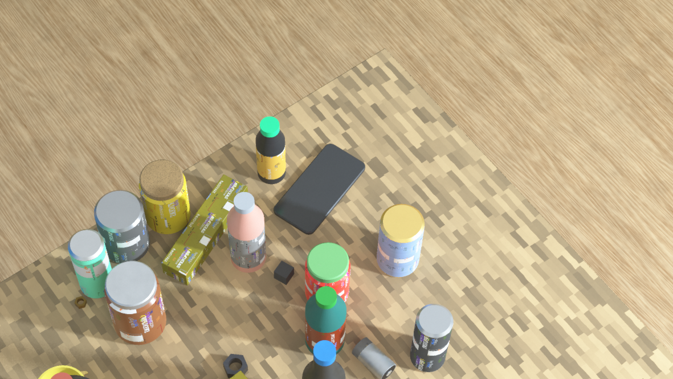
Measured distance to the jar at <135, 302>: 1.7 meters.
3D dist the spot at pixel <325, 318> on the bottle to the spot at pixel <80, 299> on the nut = 0.4 meters
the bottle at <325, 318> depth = 1.7 meters
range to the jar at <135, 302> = 1.7 meters
